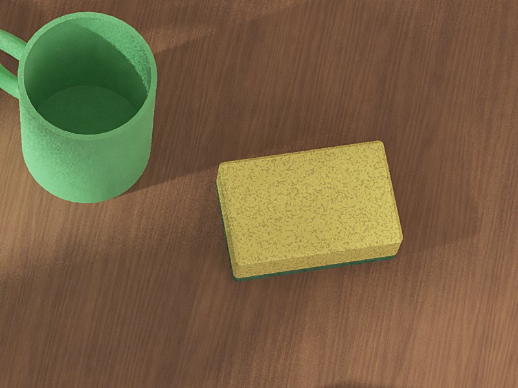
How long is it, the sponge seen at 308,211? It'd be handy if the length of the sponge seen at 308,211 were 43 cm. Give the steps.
Distance ≈ 121.5 cm
Opposite edges: (223, 223), (394, 198)
Span in pixels = √((394 - 223)² + (223 - 198)²) = 173 px
Focal length ≈ 2240 px
Physical span = distance × span in pixels / focal length = 121.5 × 173 / 2240 = 9.4 cm
